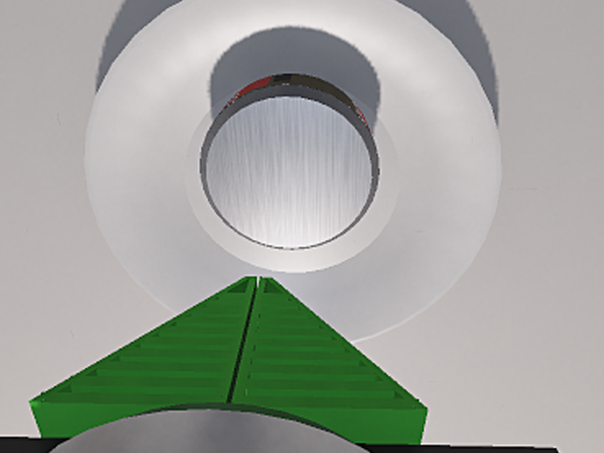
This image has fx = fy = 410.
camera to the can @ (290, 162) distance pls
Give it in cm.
It's roughly 18.2 centimetres from the lens.
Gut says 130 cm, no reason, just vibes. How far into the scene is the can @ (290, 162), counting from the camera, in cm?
Depth: 18.2 centimetres.
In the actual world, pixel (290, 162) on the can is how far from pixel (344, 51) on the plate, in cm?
5.9 centimetres or so.
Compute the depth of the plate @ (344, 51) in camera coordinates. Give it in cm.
18.3 centimetres or so.
